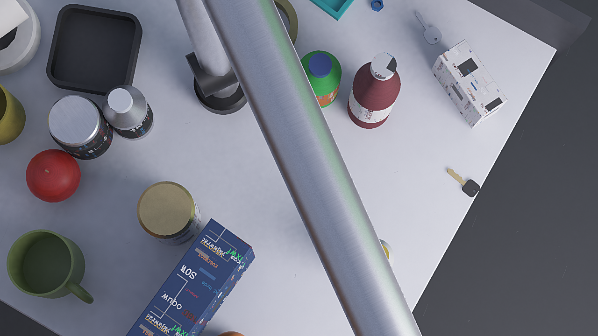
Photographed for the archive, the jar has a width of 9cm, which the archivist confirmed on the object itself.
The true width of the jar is 9cm.
